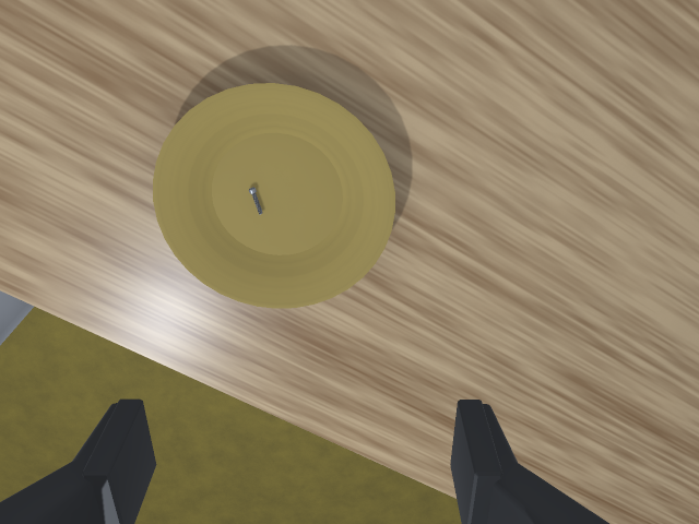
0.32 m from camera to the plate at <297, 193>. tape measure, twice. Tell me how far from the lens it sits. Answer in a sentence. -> It's 0.32 m.
